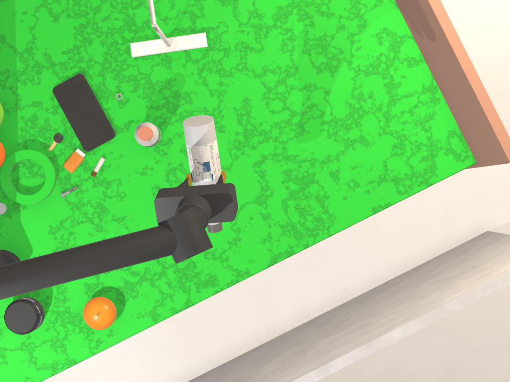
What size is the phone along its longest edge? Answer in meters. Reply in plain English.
Along its longest axis, the phone measures 0.15 m.
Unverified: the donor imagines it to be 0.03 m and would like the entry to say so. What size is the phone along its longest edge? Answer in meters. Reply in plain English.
Along its longest axis, the phone measures 0.15 m.
